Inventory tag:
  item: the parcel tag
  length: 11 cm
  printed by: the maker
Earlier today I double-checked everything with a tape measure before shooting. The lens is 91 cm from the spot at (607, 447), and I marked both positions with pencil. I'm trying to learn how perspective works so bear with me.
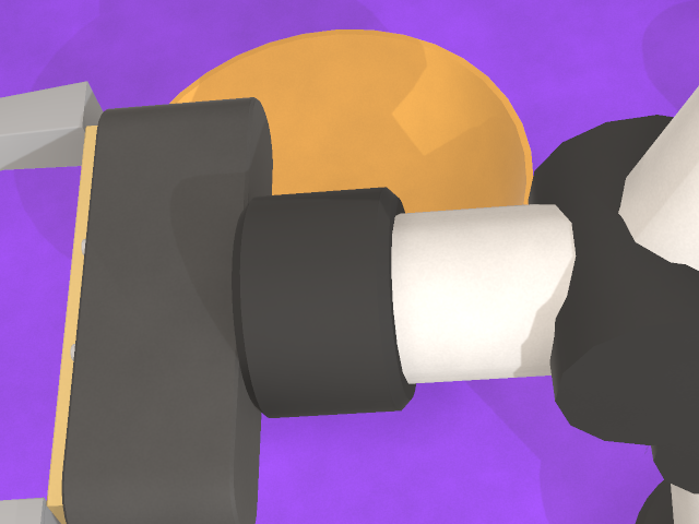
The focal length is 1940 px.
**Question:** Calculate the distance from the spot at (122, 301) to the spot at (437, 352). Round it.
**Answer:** 10 cm

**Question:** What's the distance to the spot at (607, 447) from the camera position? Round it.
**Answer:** 91 cm

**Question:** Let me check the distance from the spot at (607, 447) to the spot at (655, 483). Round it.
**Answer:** 3 cm

